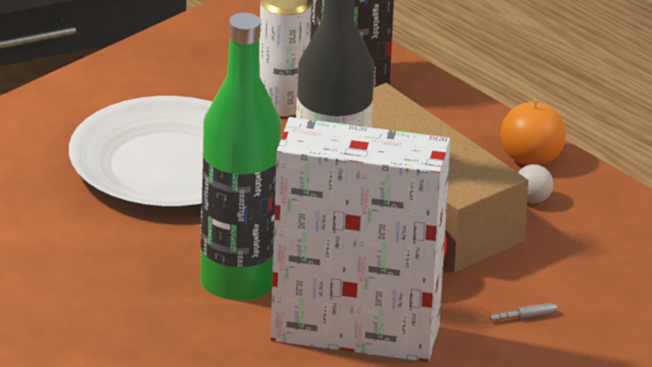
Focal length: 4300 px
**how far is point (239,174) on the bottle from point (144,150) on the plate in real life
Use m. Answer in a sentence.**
The Euclidean distance from point (144,150) on the plate to point (239,174) on the bottle measures 0.31 meters.

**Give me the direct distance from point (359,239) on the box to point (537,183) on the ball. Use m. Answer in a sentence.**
A straight line from point (359,239) on the box to point (537,183) on the ball would be 0.34 meters long.

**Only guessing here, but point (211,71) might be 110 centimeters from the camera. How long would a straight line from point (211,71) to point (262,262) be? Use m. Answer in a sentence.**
A string stretched from point (211,71) to point (262,262) would measure 0.42 meters.

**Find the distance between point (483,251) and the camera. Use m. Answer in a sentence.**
Point (483,251) is at a depth of 4.33 meters.

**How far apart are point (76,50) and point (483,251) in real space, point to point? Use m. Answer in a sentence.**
In the real scene, point (76,50) and point (483,251) are separated by 1.4 meters, point to point.

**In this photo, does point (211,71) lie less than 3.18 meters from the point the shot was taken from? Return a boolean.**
false

